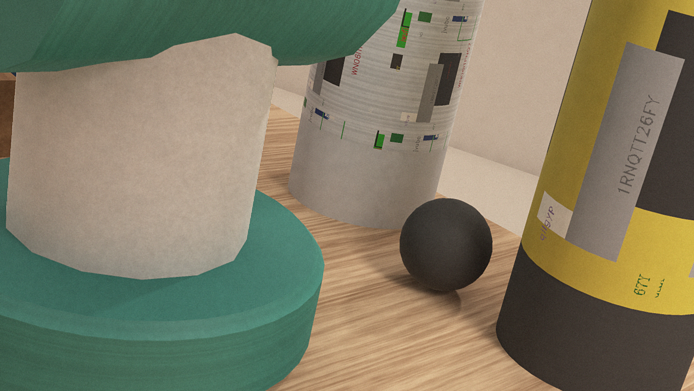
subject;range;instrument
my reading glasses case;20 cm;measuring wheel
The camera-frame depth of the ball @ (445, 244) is 38.5 cm.
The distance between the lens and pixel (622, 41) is 31.4 cm.
